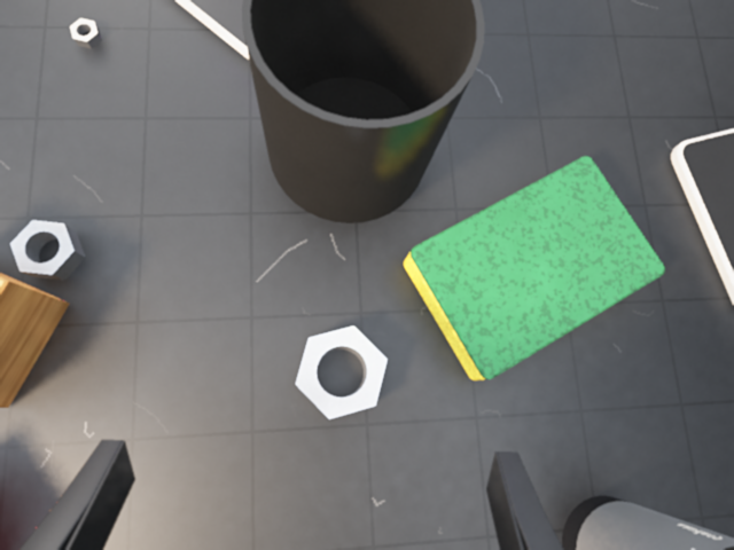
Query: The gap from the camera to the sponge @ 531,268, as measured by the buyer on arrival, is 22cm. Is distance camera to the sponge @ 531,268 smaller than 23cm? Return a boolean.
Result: True
